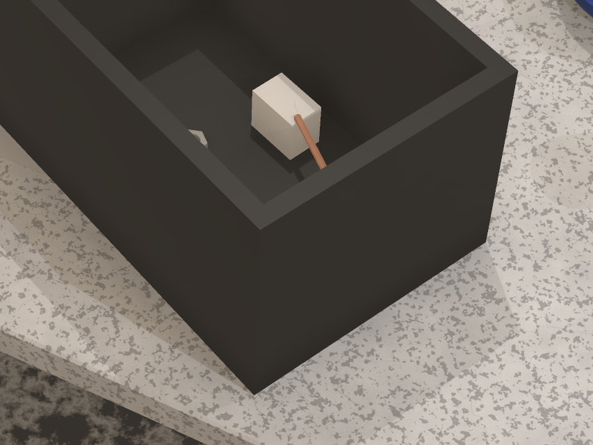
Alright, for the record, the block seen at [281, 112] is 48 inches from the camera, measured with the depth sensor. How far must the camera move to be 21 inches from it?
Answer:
27 inches
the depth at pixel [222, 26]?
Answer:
~51.6 inches
